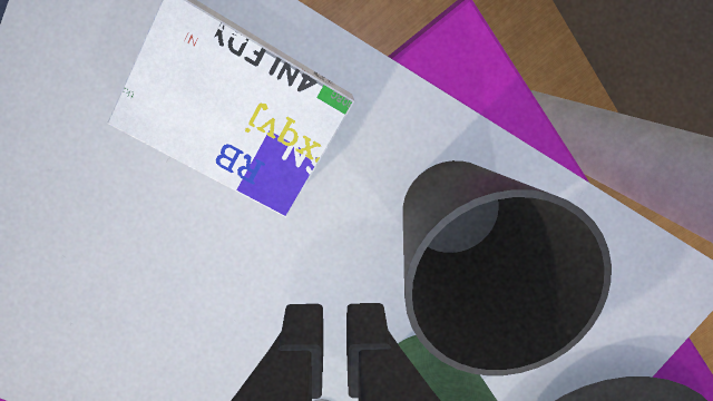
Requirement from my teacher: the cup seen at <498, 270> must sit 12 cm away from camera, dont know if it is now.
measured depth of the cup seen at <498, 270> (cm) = 26
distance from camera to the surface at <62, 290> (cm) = 29
